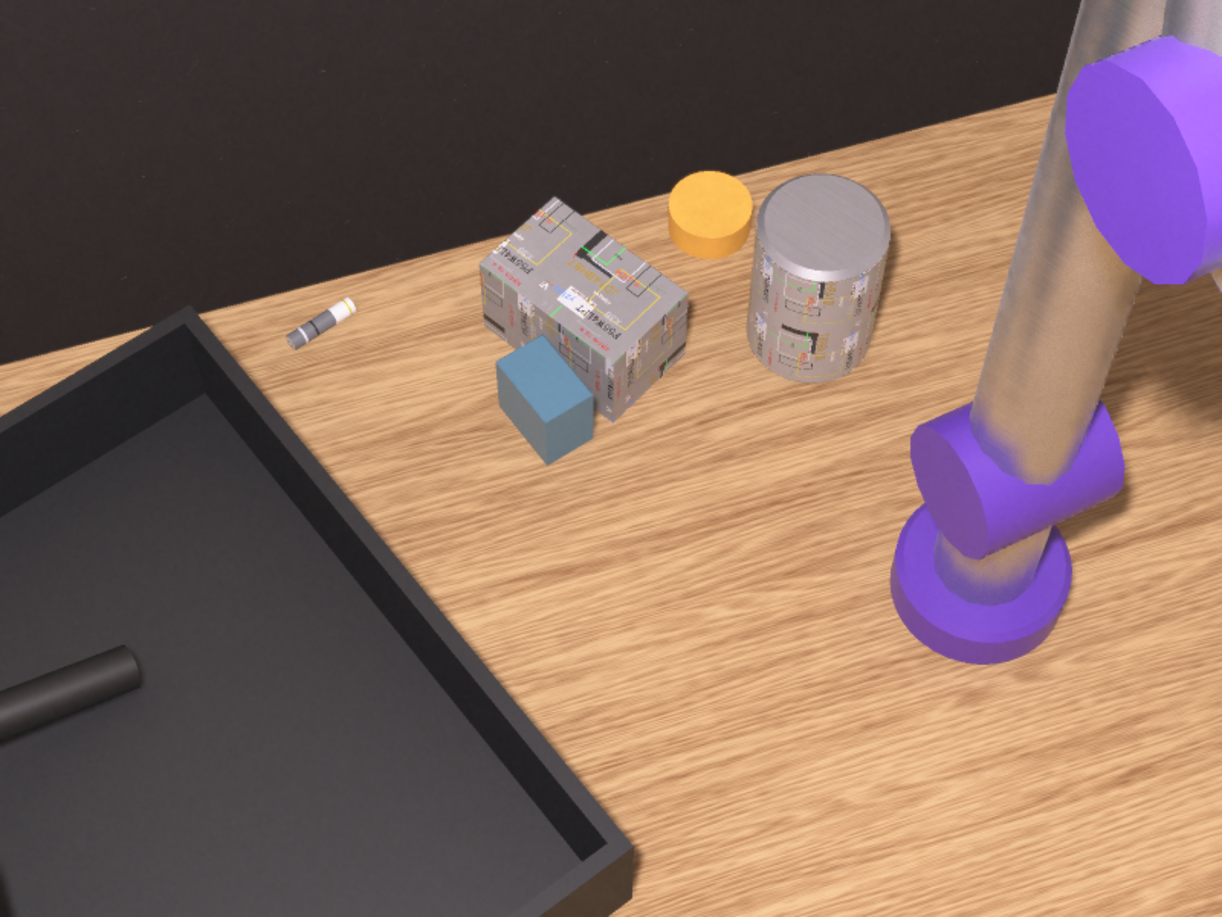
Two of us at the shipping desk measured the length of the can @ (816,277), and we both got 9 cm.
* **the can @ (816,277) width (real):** 5 cm.
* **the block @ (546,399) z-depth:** 87 cm.
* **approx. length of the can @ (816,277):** 9 cm.
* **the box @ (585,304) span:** 9 cm.
